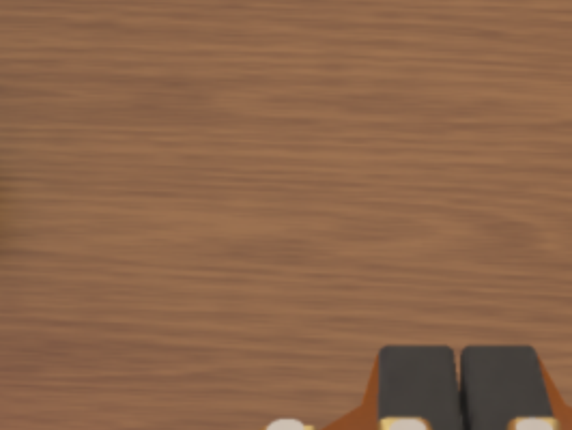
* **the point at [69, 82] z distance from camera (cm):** 30
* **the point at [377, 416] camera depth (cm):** 12.3
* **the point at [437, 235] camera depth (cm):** 26.9
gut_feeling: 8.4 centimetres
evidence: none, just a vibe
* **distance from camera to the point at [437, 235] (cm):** 26.9
